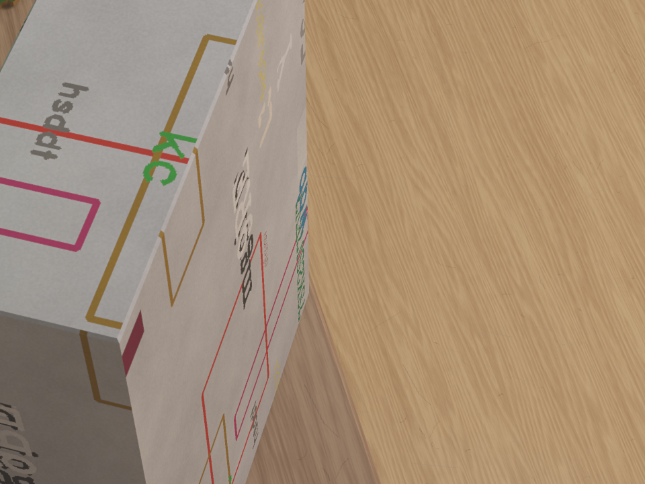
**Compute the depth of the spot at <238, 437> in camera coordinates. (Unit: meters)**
Somewhere near 0.579 m.

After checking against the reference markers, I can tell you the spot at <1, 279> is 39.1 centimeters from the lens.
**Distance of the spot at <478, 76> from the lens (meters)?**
1.452 m.

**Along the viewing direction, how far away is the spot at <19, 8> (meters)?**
It's 0.715 m away.

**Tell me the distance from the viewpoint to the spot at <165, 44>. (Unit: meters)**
The depth is 0.432 m.

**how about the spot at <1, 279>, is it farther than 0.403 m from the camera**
No

